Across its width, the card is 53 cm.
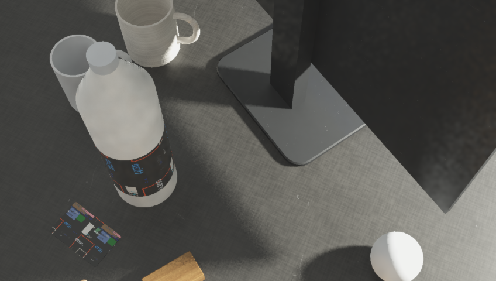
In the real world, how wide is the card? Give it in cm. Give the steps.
53 cm can't be right, so I'll go by the picture.
Distance ≈ 88.3 cm
Edge pixels: (72, 249), (97, 218)
Size in pixels = √((97 − 72)² + (249 − 218)²) = 40 px
Focal length ≈ 650 px
Real size = distance × size in pixels ÷ focal length = 88.3 × 40 ÷ 650 = 5.4 cm
